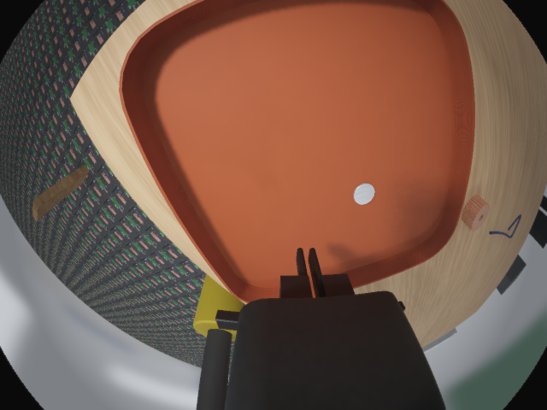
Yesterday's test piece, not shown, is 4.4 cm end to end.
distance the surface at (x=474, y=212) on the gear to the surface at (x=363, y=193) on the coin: 17.5 cm
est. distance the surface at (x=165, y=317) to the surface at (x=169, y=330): 52.2 cm
